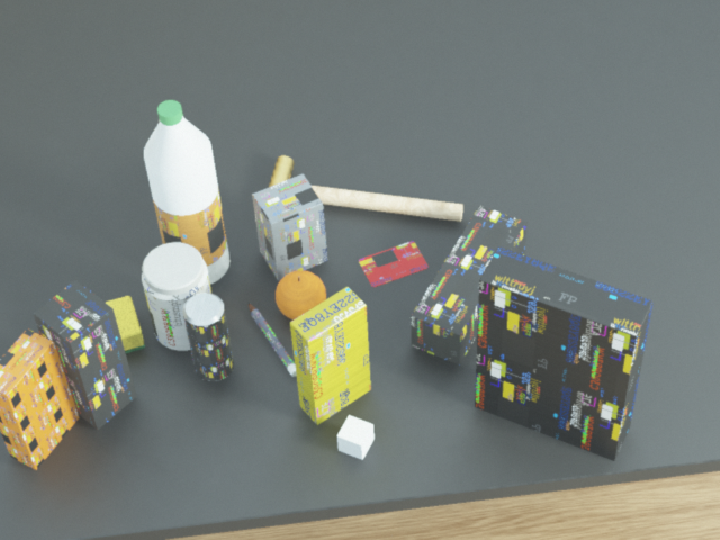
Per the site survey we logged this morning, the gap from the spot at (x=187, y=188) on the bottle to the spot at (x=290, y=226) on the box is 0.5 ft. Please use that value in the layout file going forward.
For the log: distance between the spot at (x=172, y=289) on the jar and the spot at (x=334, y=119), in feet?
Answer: 1.5 ft
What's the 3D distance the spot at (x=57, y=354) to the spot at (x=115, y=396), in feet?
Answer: 0.4 ft
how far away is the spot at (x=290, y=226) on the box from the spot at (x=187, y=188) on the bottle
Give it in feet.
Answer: 0.5 ft
